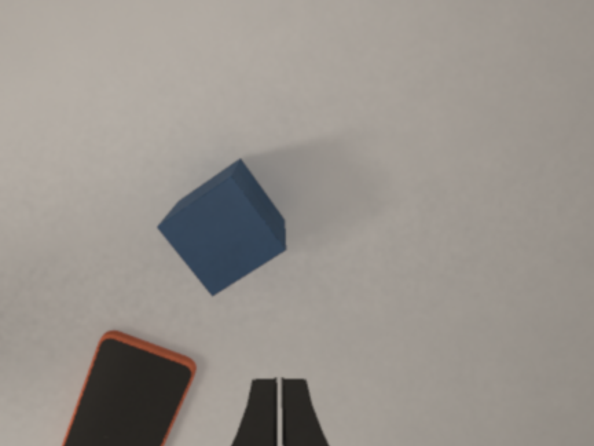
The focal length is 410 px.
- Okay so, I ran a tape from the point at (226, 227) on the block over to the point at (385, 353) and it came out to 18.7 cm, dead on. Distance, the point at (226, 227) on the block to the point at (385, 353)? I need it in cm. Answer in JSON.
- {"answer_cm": 18.7}
